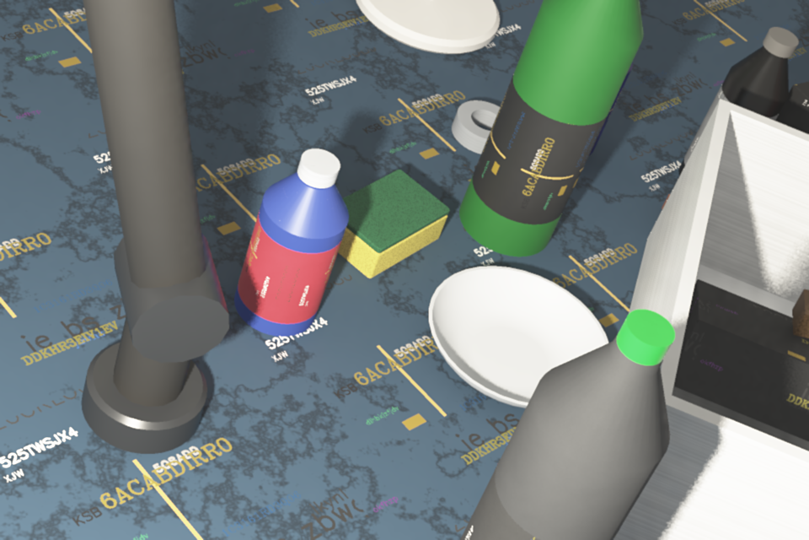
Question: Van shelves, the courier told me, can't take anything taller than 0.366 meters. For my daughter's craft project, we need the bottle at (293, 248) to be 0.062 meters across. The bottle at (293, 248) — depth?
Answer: 1.198 meters, roughly.

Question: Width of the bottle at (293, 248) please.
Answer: My estimate is 0.066 meters.

